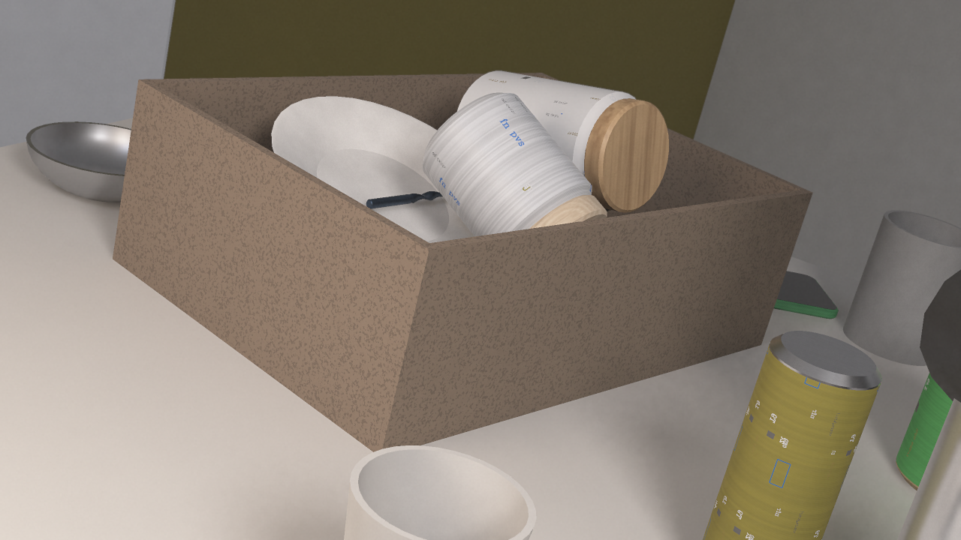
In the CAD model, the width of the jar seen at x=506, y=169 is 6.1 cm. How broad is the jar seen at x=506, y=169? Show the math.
Real size ≈ 6.1 cm (given)
No estimate is needed, so the answer is 6.1 cm.
